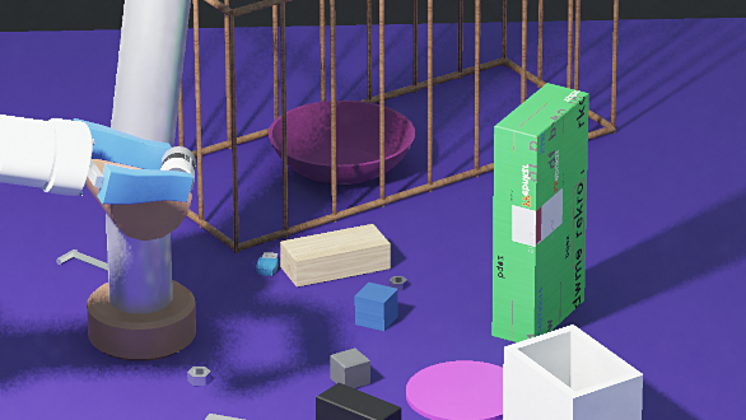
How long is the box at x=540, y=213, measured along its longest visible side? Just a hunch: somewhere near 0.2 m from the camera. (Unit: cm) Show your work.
Distance ≈ 352.8 cm
Edge pixels: (536, 337), (542, 89)
Apparent size = √((542 − 536)² + (337 − 89)²) = 248 px
Focal length ≈ 4420 px
Physical size = distance × apparent size / focal length = 352.8 × 248 / 4420 = 19.8 cm
